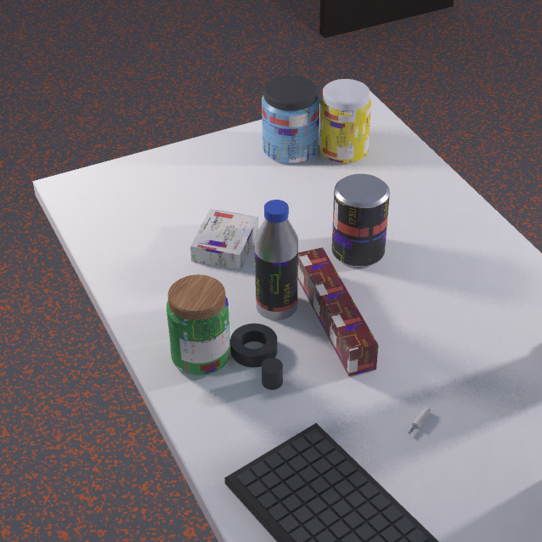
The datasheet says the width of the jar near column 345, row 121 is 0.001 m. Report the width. That 0.001 m doesn't fit this picture. I'd estimate 0.07 m.
